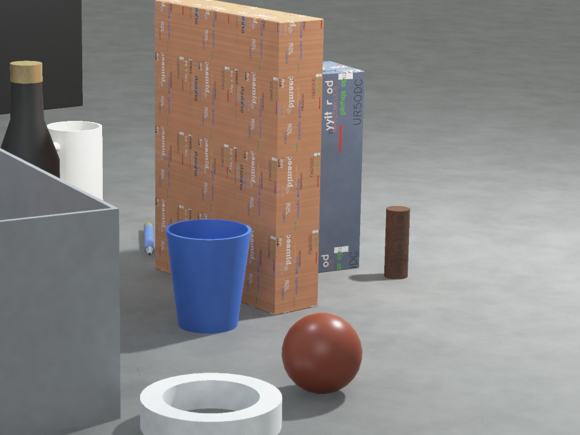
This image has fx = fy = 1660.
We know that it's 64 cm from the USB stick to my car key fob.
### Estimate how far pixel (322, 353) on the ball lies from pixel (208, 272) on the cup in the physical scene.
20 cm

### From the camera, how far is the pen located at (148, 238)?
182 cm

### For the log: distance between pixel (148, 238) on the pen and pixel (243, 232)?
29 cm

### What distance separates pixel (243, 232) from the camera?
155 cm

